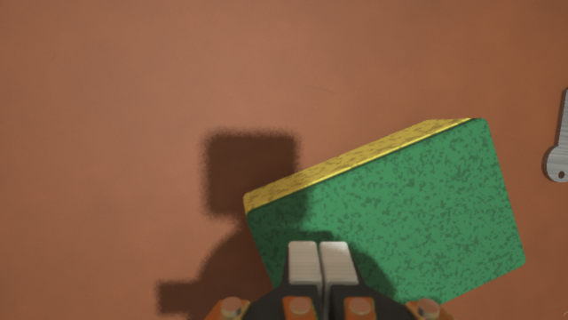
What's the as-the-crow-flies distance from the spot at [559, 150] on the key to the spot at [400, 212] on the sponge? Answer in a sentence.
The straight-line distance between the spot at [559, 150] on the key and the spot at [400, 212] on the sponge is 4.5 inches.

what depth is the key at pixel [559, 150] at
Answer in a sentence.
Along the camera's viewing axis, the key at pixel [559, 150] is 7 inches out.

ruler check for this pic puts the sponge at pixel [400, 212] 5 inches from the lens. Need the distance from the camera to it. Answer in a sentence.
The distance from the camera to the sponge at pixel [400, 212] is 5 inches.

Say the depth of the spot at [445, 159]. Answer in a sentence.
The camera sees the spot at [445, 159] at a depth of 5 inches.

